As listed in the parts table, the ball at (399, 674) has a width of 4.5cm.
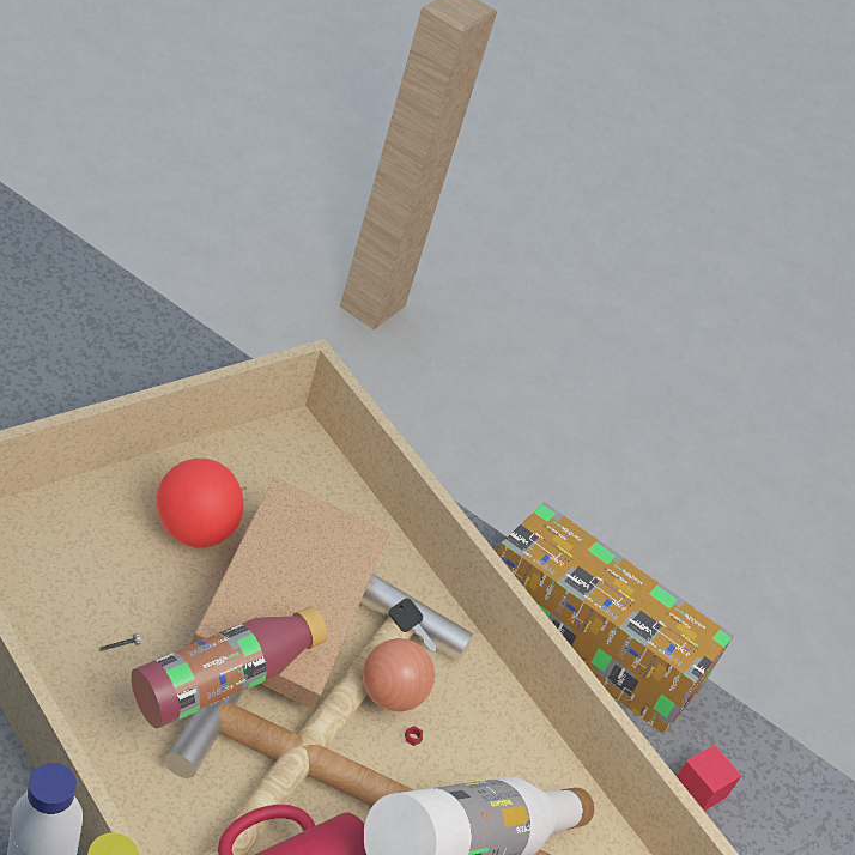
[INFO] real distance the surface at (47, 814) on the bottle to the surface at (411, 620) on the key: 31.9cm.
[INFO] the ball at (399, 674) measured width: 4.5cm.
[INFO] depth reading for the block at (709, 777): 106.2cm.
